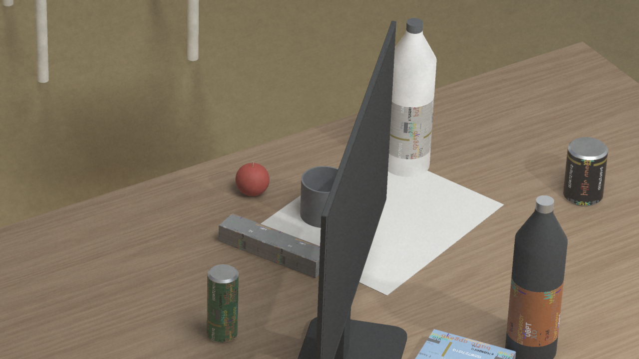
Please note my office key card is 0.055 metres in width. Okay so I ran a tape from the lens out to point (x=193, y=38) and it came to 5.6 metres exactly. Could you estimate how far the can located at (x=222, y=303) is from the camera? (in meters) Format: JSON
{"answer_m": 3.84}
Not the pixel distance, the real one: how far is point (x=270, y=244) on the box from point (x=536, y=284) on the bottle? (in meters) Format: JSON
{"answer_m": 0.46}
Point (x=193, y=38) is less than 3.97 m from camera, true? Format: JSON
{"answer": false}
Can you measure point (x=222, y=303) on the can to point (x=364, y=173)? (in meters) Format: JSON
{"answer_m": 0.3}
